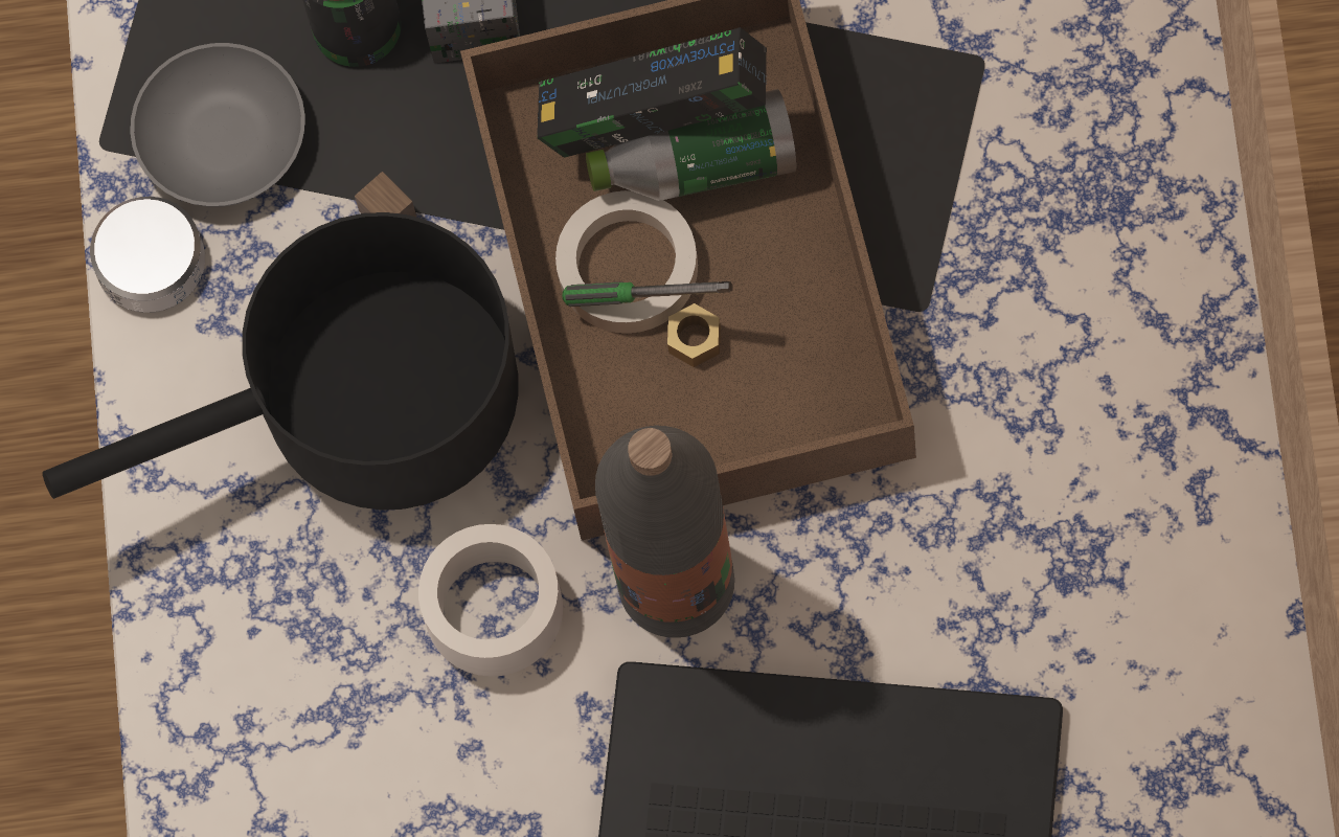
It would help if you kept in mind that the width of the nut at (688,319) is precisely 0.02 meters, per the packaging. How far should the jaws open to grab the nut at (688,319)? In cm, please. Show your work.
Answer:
True size = 2.0 cm (your figure)
There's nothing to calculate: the width is 2.0 cm.
